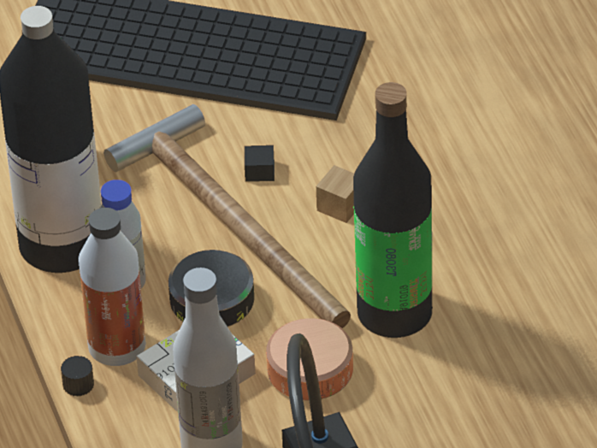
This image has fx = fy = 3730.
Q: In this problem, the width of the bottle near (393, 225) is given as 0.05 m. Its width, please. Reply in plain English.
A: The true width of the bottle near (393, 225) is 0.05 m.
